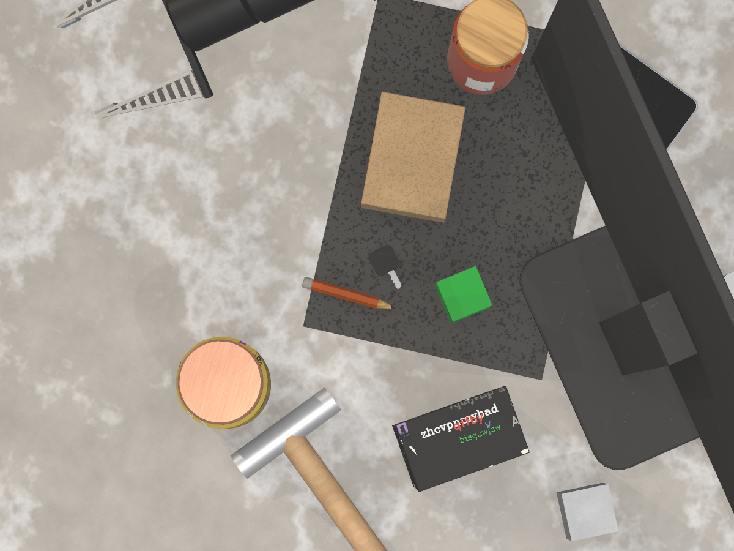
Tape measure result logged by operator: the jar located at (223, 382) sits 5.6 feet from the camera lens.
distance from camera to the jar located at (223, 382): 5.6 feet.
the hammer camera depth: 5.8 feet.
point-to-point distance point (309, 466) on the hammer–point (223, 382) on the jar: 0.4 feet.
